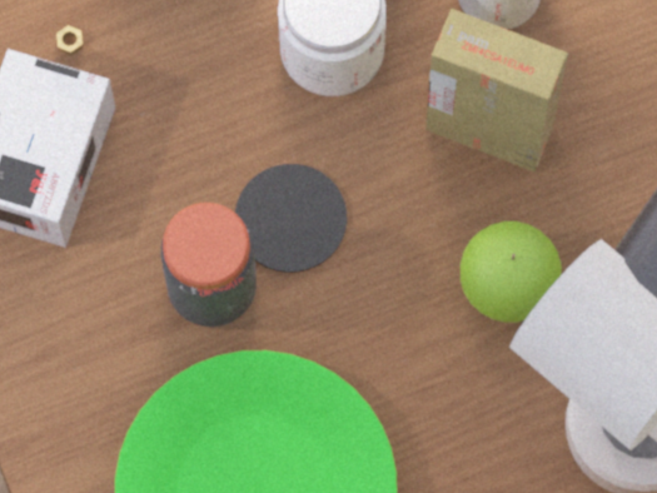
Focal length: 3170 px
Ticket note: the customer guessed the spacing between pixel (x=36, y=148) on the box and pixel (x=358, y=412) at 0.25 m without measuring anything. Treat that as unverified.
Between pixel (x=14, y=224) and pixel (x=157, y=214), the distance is 0.11 m.
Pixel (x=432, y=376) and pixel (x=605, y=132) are 0.24 m apart.
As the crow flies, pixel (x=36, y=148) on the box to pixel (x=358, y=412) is 0.31 m.
